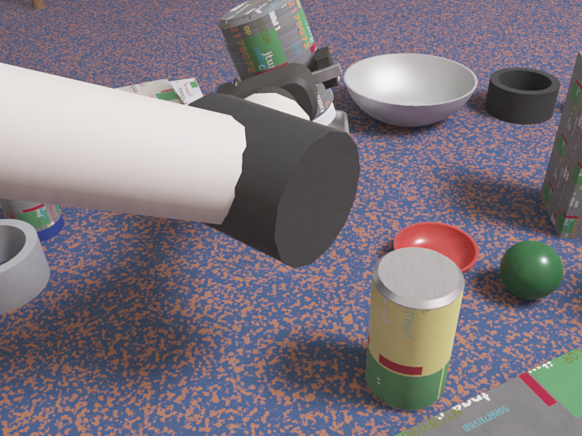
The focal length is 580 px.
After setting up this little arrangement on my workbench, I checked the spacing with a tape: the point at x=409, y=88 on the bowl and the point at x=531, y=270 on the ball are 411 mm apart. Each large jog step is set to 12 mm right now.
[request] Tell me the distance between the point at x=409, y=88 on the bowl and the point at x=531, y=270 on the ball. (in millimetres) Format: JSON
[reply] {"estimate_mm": 411}
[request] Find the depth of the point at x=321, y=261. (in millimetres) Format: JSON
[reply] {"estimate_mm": 531}
